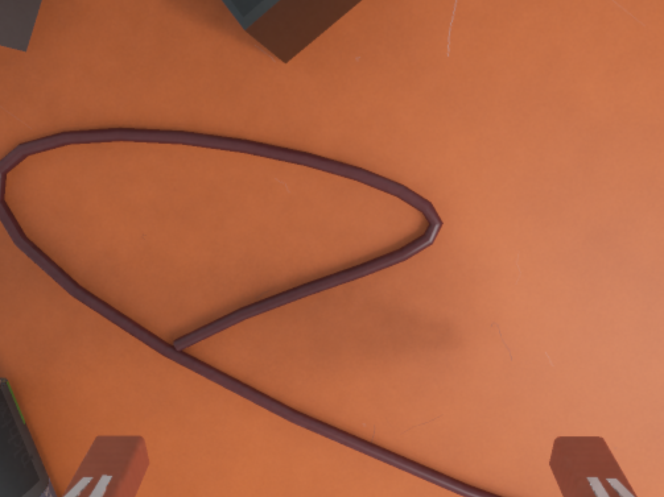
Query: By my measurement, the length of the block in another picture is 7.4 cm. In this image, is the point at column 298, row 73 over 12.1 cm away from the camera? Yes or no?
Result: Yes
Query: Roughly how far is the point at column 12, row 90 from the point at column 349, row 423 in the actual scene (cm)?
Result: 14.1 cm
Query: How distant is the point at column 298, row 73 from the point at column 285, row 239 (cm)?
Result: 4.7 cm
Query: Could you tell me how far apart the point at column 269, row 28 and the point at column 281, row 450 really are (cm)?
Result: 12.5 cm
